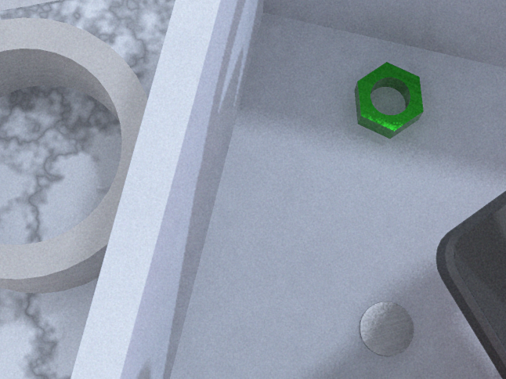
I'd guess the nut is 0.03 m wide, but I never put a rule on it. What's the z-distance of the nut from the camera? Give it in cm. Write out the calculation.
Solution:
True span ~ 2.9 cm
Opposite edges: (356, 85), (421, 115)
Span in pixels = sqrt((421 - 356)**2 + (115 - 85)**2) = 72 px
Focal length ~ 1090 px
Distance from the camera = focal length * true span / span in pixels = 1090 * 2.9 / 72 = 43.9 cm
